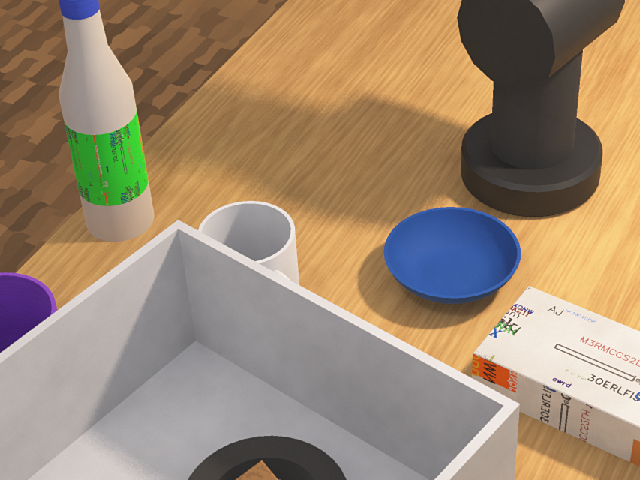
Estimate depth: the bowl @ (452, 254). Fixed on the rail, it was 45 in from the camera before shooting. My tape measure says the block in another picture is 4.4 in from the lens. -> 45 in
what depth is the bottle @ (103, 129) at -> around 43.4 in
